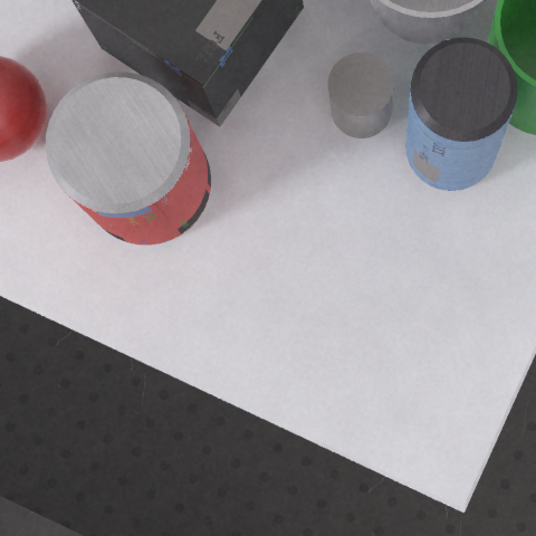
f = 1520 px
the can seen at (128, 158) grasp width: 2.8 in
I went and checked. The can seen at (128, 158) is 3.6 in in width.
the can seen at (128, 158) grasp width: 3.6 in
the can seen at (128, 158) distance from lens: 38.8 in
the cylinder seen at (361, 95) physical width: 1.7 in
